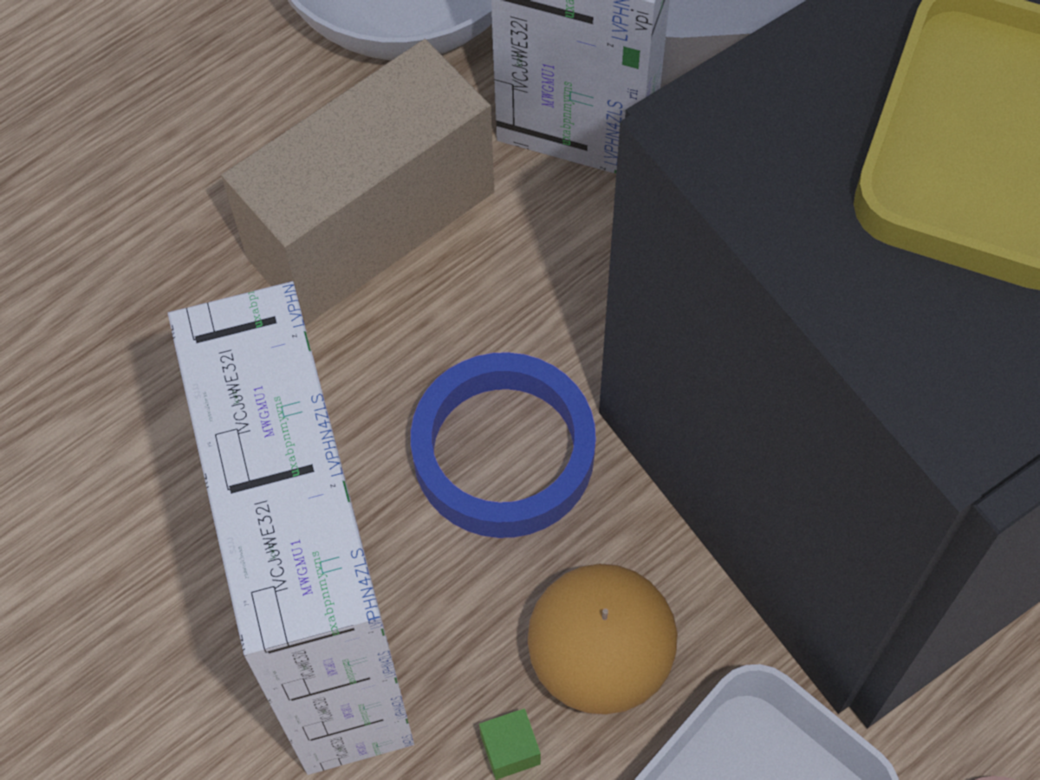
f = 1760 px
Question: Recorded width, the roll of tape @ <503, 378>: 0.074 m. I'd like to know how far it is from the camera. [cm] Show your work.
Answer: Physical size ≈ 7.4 cm (as stated)
Endpoints: (411, 445), (594, 445)
Apparent size = 594 − 411 = 183 px
Distance = focal length × physical size ÷ apparent size = 1760 × 7.4 ÷ 183 = 71.2 cm
